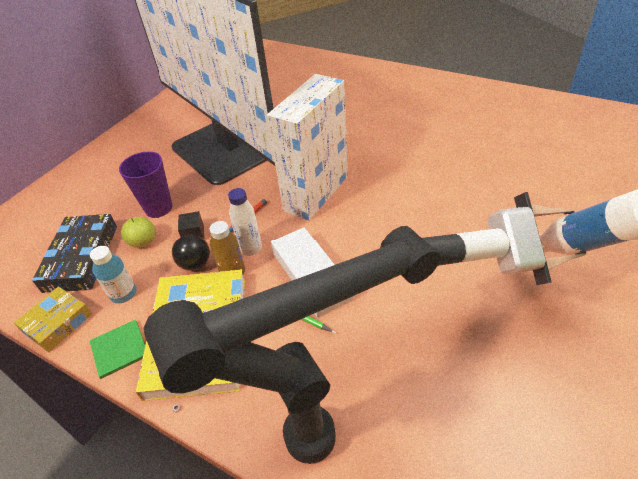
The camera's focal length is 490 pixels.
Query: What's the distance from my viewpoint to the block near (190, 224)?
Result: That's 92.4 centimetres.
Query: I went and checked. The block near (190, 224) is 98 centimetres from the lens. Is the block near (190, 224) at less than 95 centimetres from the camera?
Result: No
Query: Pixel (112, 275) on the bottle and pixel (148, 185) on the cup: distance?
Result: I get 22.2 centimetres.
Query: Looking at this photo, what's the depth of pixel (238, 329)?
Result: The depth is 45 centimetres.
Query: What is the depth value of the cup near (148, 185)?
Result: That's 99.1 centimetres.
